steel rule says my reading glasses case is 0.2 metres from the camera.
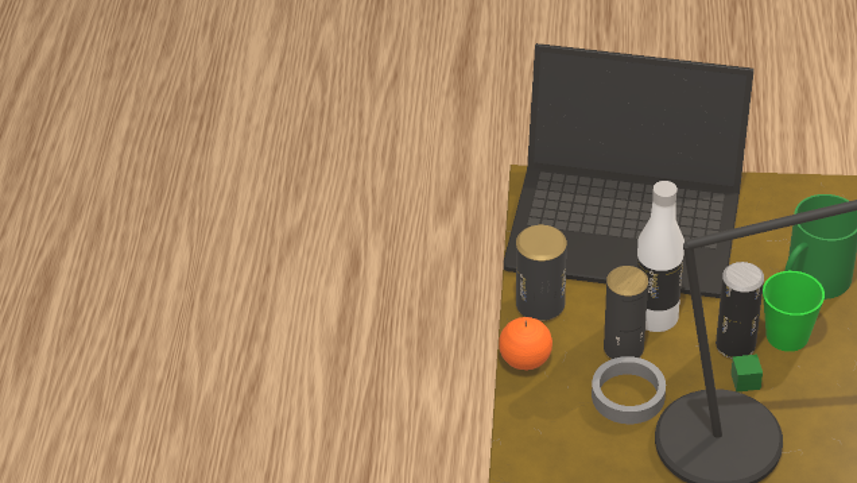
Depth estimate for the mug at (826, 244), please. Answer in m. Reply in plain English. Looks like 2.75 metres.
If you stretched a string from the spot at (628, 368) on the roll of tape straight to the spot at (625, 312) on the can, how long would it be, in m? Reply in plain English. Around 0.09 metres.
